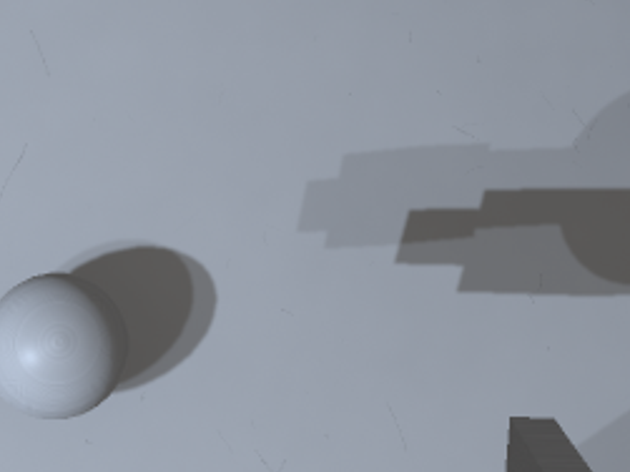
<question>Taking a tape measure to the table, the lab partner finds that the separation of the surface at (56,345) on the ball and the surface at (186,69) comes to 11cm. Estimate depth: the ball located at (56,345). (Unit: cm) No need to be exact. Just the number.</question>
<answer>25</answer>
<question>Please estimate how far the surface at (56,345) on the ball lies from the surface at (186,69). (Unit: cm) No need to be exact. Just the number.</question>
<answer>11</answer>
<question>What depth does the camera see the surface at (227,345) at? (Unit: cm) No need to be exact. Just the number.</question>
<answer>31</answer>
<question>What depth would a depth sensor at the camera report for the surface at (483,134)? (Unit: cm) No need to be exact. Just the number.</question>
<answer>34</answer>
